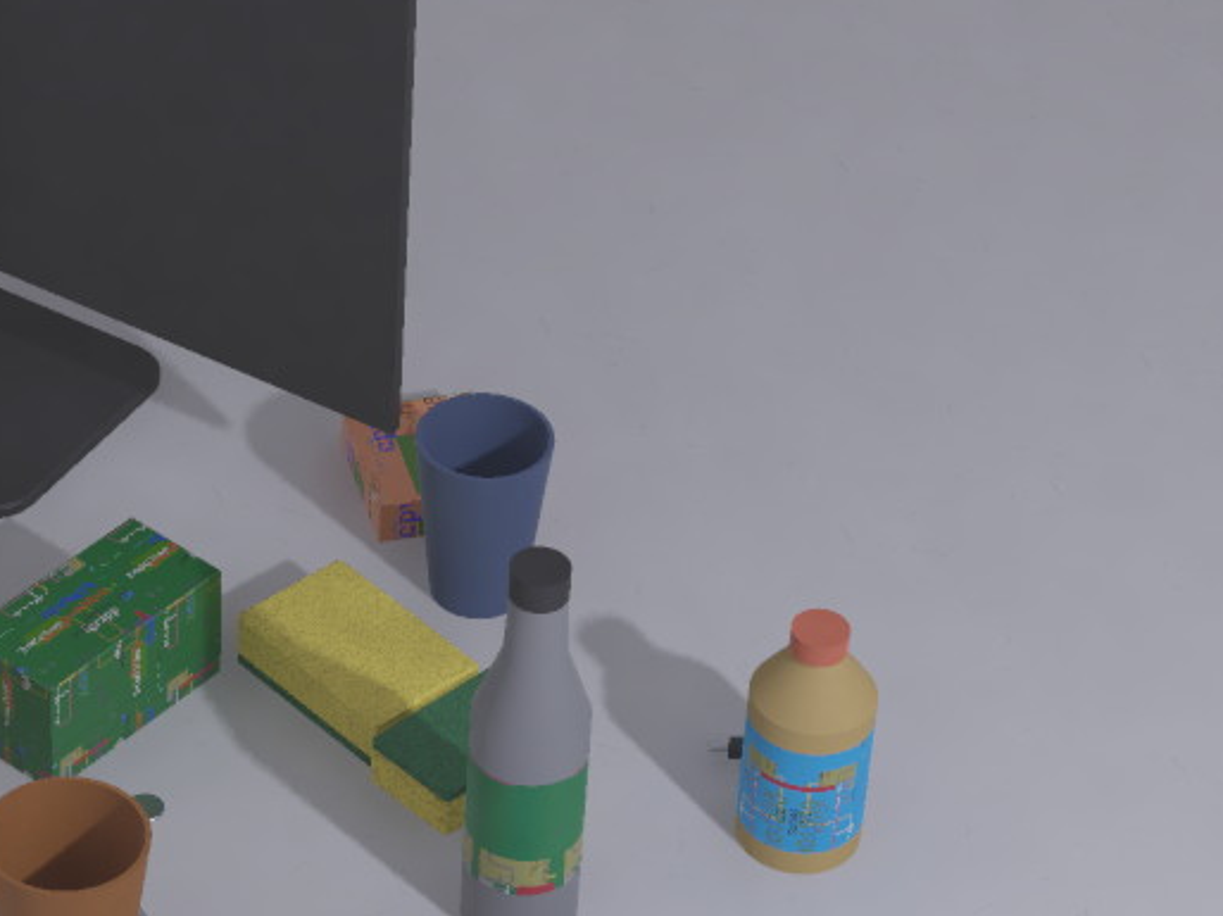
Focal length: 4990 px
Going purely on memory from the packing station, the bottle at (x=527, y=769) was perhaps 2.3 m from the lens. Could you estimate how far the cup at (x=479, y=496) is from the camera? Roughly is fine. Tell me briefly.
Somewhere near 2.6 m.
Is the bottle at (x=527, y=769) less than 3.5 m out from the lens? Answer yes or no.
Yes.
